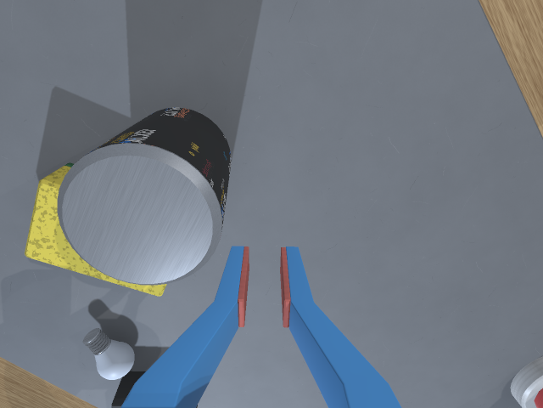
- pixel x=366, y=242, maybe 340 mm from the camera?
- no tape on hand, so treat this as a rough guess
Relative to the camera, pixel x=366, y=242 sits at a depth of 291 mm.
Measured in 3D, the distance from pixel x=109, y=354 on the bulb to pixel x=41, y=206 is 157 mm.
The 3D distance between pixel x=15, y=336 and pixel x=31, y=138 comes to 202 mm.
